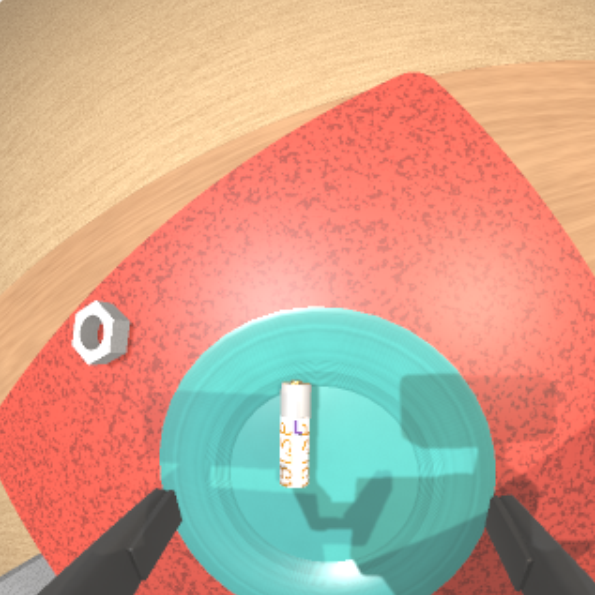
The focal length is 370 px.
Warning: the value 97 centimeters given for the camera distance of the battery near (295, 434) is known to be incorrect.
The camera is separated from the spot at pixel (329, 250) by 19.1 centimeters.
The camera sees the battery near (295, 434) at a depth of 15.9 centimeters.
